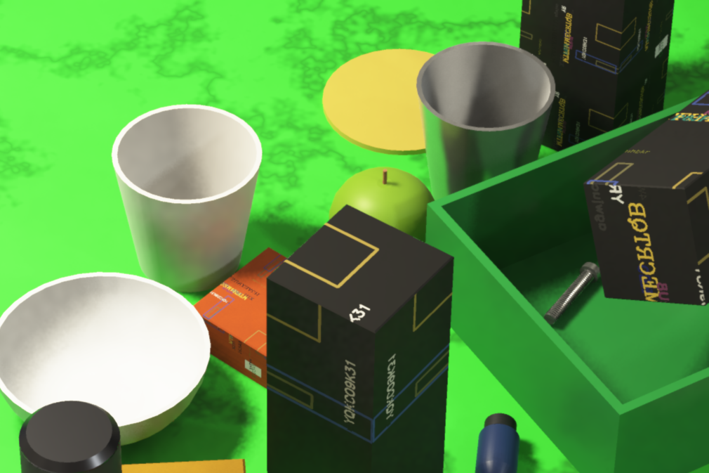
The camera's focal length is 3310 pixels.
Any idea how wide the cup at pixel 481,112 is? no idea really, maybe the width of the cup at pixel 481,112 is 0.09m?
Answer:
0.08m.
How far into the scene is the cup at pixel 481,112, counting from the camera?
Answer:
2.06m.
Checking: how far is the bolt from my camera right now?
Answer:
1.98m.
